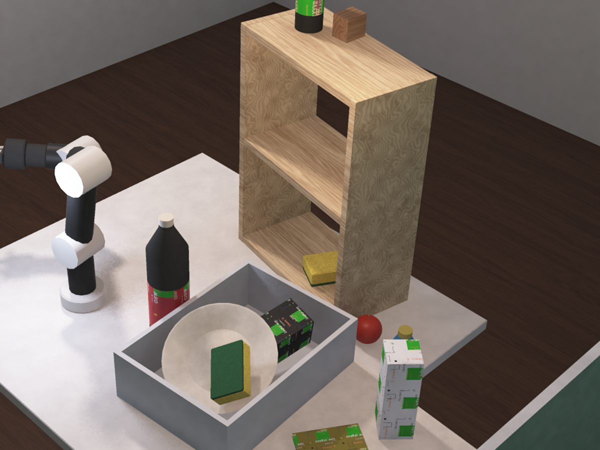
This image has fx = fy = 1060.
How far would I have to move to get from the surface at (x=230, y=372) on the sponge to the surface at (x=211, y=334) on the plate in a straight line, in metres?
approx. 0.13 metres
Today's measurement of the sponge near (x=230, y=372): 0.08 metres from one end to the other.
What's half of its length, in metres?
0.04 metres
